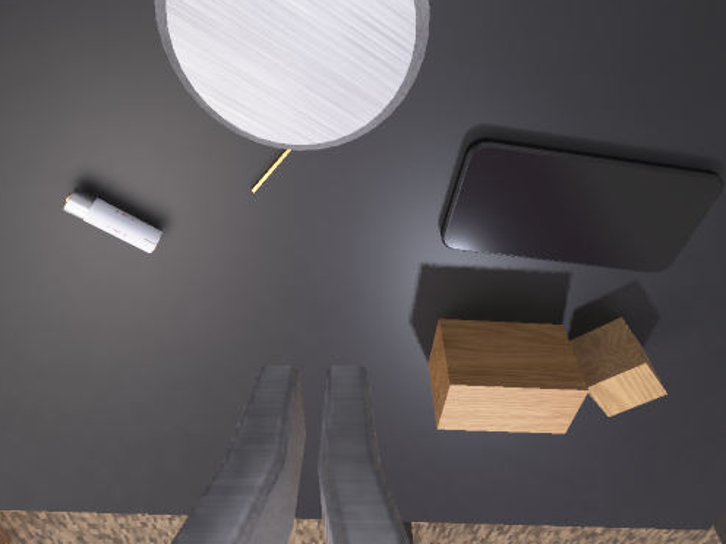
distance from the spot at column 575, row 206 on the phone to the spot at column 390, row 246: 10.8 cm
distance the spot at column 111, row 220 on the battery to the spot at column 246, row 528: 27.6 cm
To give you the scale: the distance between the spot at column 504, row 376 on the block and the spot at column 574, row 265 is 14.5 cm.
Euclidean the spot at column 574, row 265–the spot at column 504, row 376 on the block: 14.5 cm
